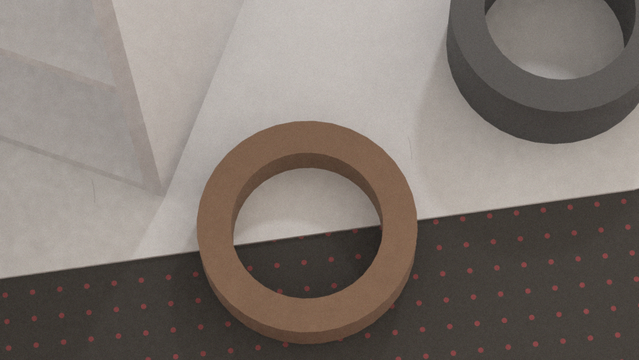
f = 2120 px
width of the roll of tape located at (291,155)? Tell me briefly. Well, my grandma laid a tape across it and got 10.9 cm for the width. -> From what you told me, 10.9 cm.
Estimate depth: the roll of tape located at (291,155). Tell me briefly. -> 106.4 cm.
